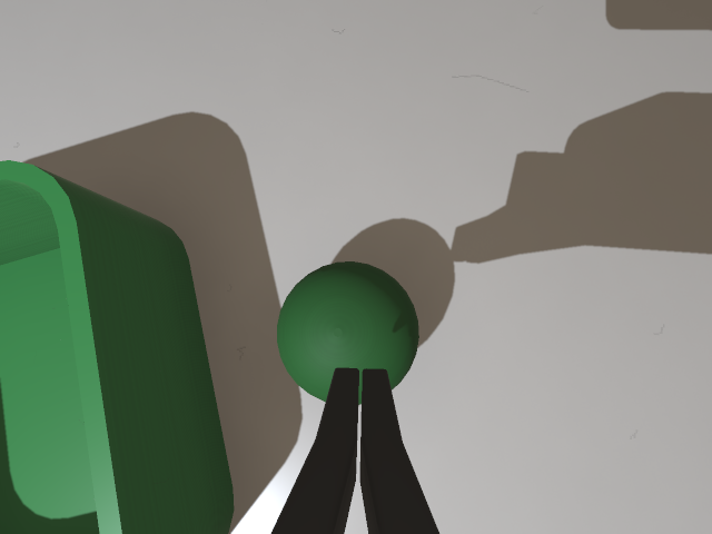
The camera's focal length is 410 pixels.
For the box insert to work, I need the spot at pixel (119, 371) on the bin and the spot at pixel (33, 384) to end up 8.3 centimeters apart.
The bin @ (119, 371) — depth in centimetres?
I'd estimate 13.6 centimeters.

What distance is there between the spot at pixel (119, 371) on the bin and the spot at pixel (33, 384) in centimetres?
10.8 centimeters or so.

